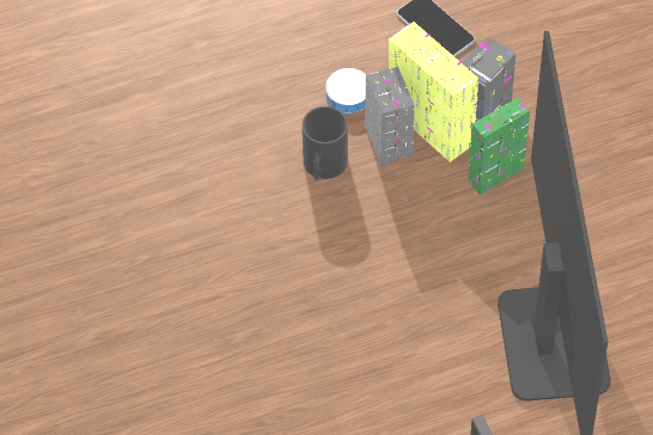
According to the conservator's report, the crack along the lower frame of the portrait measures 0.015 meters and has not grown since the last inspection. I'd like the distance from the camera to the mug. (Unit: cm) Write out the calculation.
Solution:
Actual size ≈ 7.9 cm
Endpoints: (303, 144), (347, 144)
Size in pixels = 347 - 303 = 44 px
Focal length ≈ 2440 px
Distance = focal length · actual size / size in pixels = 2440 · 7.9 / 44 = 438.1 cm
